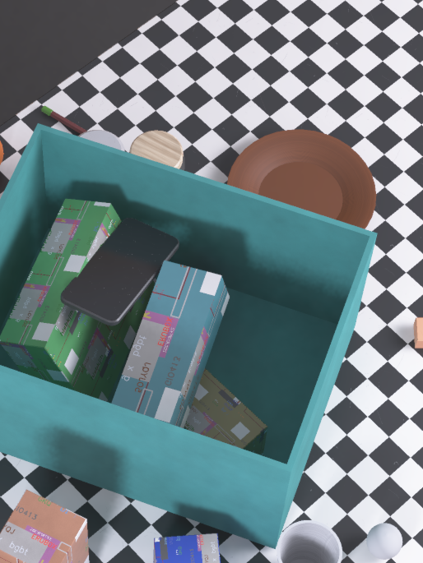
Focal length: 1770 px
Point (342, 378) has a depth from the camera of 209 cm.
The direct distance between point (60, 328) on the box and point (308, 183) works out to 44 cm.
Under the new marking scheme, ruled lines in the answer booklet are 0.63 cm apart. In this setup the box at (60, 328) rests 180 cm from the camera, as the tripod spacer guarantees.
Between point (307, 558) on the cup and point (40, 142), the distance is 52 cm.
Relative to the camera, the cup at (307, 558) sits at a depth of 184 cm.
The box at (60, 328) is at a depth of 180 cm.
